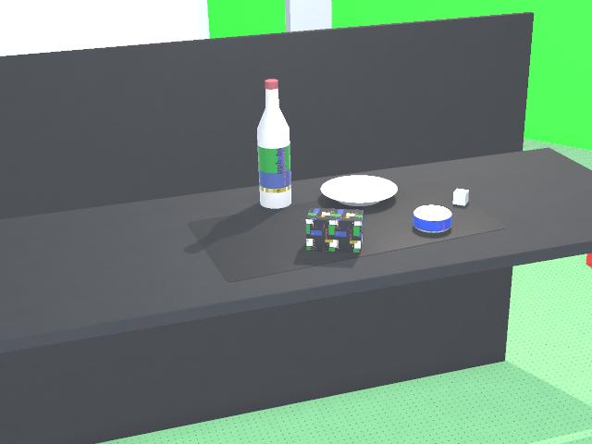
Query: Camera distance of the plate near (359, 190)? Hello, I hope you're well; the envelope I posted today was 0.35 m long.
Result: 2.13 m
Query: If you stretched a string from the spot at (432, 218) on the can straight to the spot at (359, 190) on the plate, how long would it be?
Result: 0.3 m
